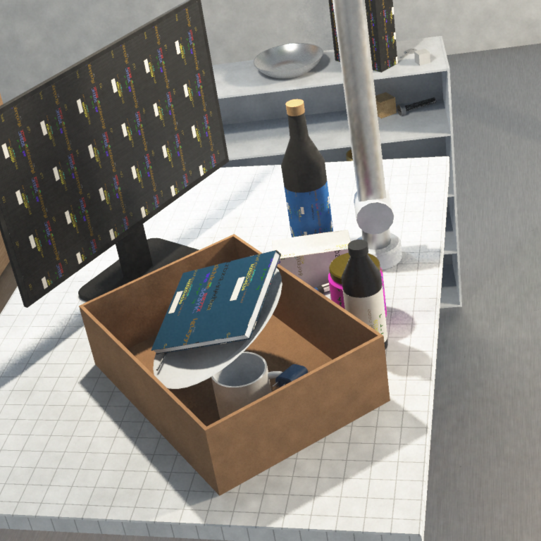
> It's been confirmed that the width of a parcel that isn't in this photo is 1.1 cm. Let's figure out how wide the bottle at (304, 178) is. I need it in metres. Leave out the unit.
0.07
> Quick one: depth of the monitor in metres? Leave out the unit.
1.85
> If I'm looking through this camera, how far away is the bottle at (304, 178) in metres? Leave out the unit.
1.86
